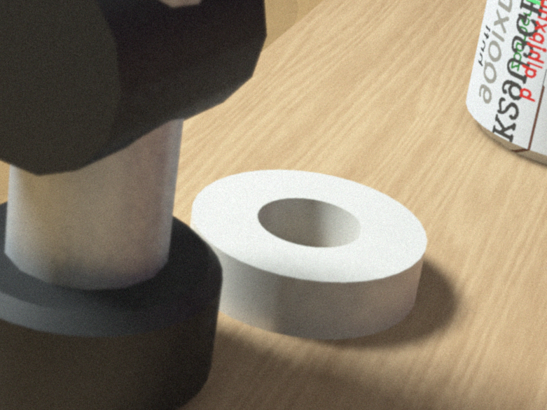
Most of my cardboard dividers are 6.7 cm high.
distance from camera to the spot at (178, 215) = 46 cm
